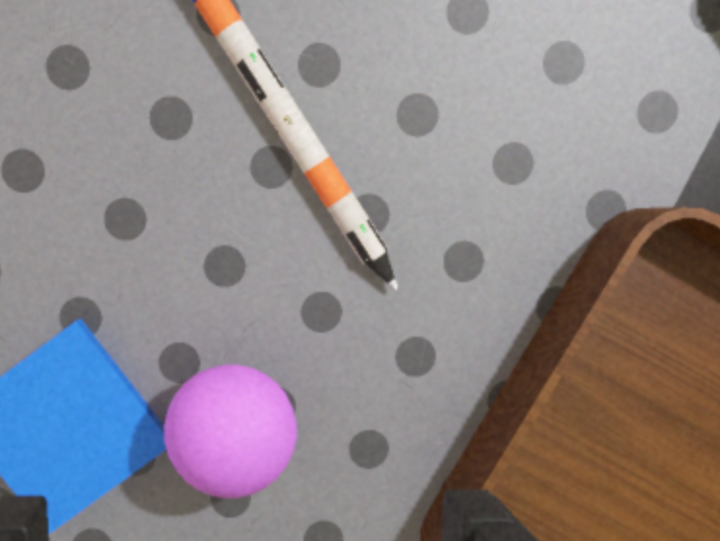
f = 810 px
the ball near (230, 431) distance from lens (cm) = 23.7
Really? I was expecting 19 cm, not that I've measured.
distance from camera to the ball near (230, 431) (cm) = 23.7
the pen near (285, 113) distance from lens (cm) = 26.4
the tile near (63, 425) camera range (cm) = 26.2
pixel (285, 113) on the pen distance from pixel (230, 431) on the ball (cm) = 10.3
